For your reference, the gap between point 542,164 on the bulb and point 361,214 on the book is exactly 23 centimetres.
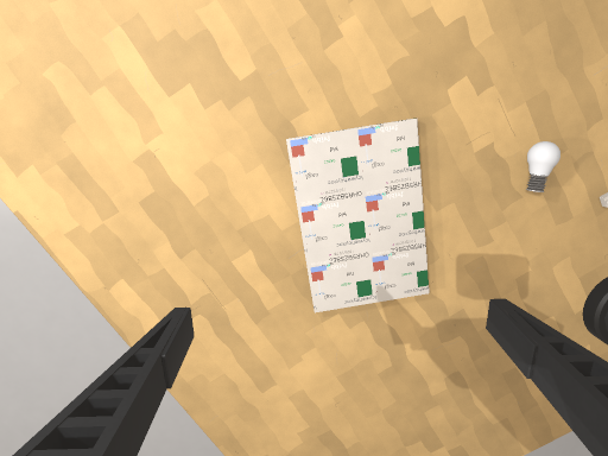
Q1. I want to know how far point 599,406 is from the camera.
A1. 8.8 centimetres.

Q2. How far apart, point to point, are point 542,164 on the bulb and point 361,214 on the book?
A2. 23 centimetres.

